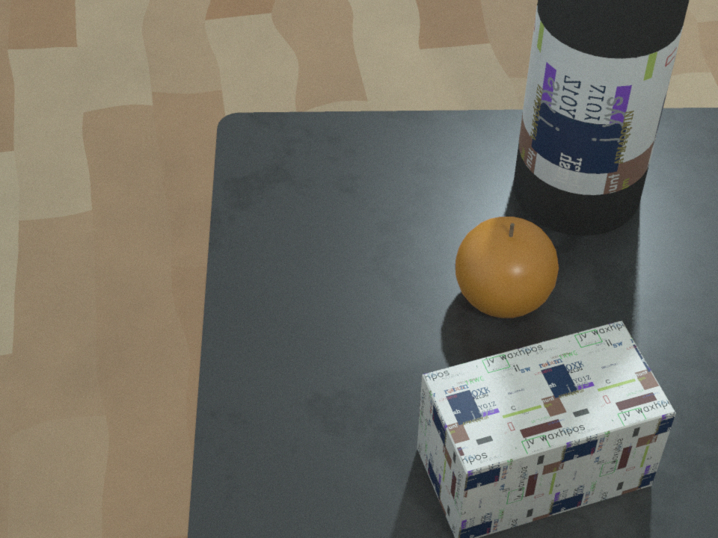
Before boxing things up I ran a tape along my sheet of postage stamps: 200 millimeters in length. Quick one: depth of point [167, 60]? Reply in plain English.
Close to 999 millimeters.

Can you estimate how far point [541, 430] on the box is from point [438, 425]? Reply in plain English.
Straight line: 56 millimeters.

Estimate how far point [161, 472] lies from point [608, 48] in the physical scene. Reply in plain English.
357 millimeters or so.

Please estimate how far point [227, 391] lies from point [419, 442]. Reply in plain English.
Roughly 124 millimeters in a straight line.

